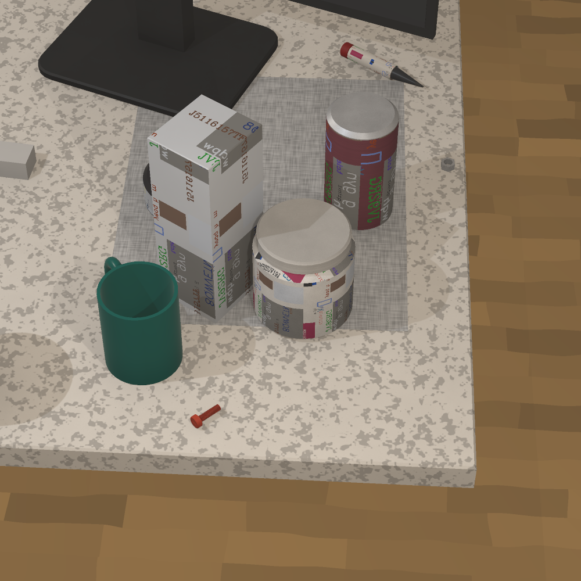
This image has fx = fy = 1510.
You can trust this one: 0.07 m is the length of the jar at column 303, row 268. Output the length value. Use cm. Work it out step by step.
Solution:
Real size ≈ 7.0 cm, as given
Answer: 7.0 cm
